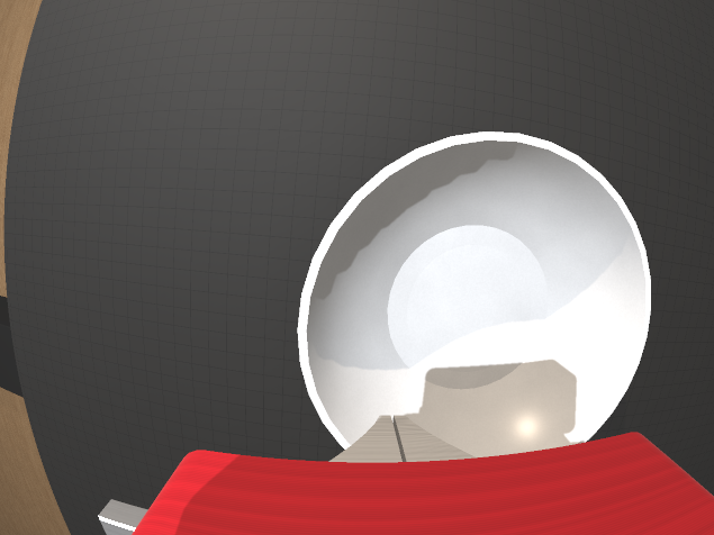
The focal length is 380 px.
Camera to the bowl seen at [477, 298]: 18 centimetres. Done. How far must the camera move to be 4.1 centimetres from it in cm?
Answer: 13.9 centimetres
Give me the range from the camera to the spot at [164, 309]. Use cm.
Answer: Around 18.7 centimetres
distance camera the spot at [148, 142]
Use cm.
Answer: Around 17.4 centimetres
